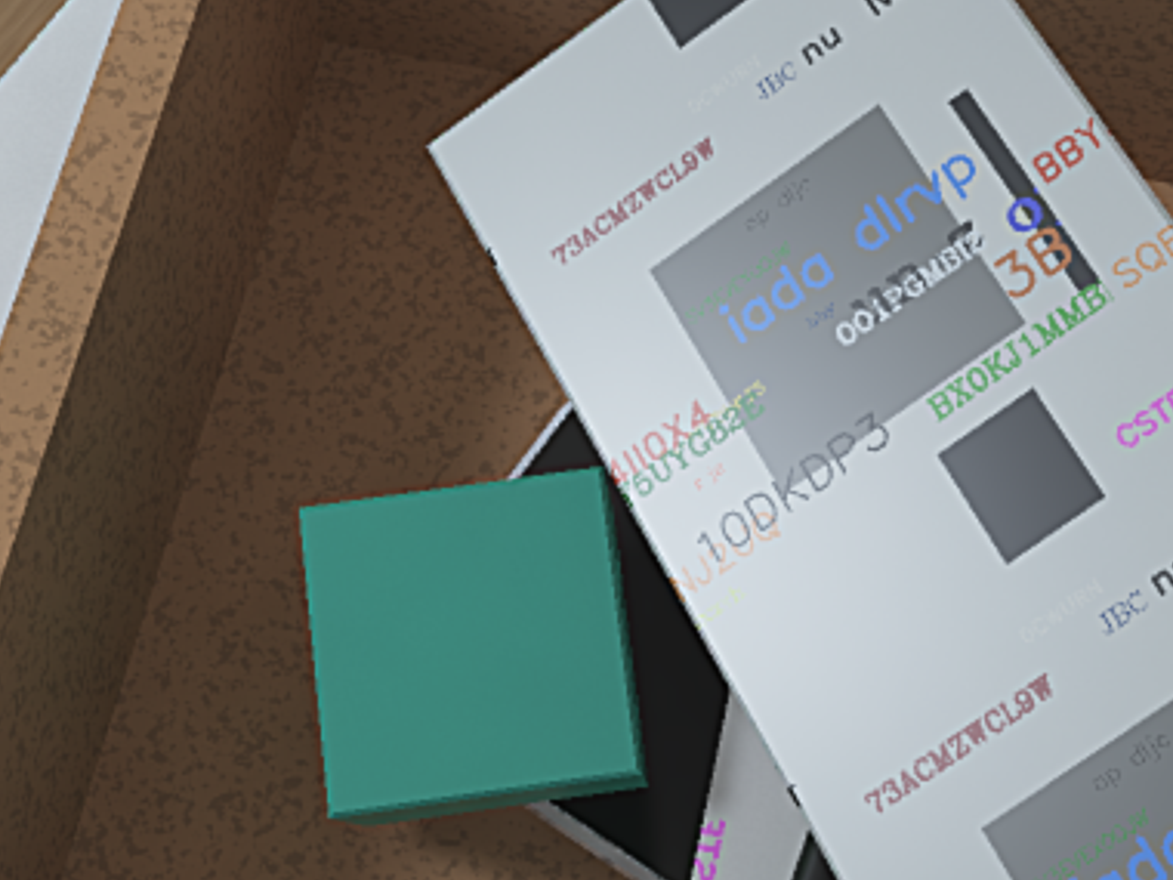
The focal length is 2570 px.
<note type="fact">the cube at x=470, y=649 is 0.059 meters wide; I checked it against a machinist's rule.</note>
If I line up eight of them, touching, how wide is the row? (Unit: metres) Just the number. 0.472
